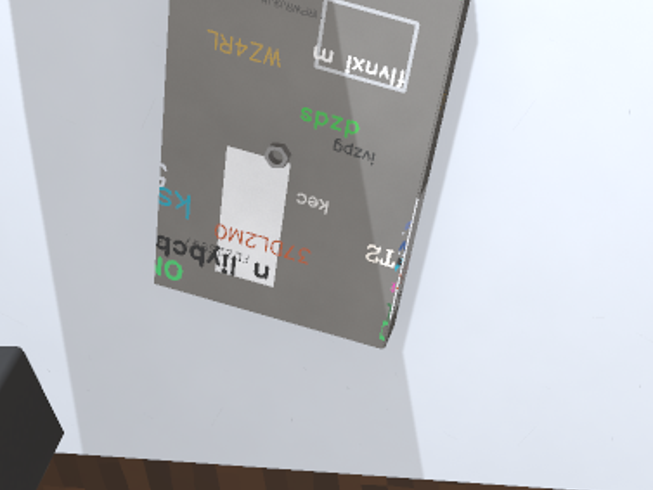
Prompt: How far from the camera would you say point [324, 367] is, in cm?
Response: 43.6 cm

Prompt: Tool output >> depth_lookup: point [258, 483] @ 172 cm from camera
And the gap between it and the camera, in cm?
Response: 172 cm

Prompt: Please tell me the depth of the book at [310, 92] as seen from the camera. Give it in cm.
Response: 32.7 cm

